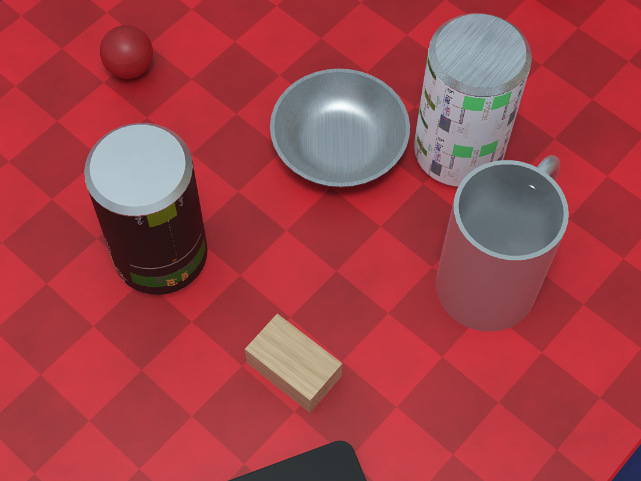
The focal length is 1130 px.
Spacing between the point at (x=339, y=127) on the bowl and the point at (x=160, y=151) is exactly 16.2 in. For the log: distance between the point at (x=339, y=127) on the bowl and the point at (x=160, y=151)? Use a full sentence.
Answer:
As the crow flies, the point at (x=339, y=127) on the bowl to the point at (x=160, y=151) is 16.2 in.
